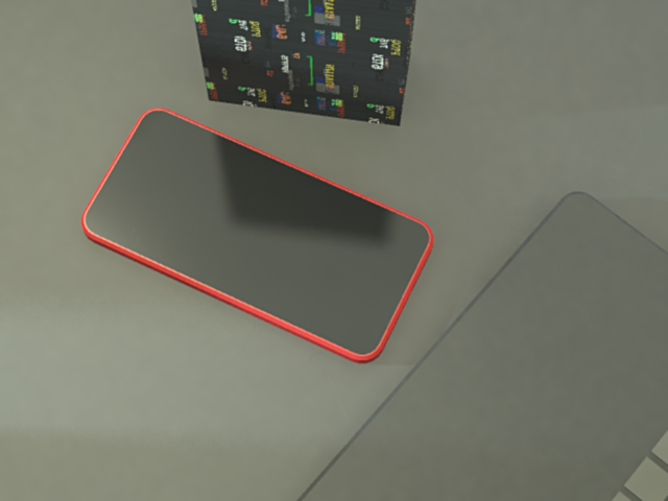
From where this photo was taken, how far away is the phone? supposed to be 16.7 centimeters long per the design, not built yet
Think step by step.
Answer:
Actual size ≈ 14.7 cm
Edge pixels: (112, 164), (406, 300)
Size in the image = √((406 − 112)² + (300 − 164)²) = 324 px
Focal length ≈ 1400 px
Depth = focal length × actual size ÷ size in the image = 1400 × 14.7 ÷ 324 = 63.5 cm
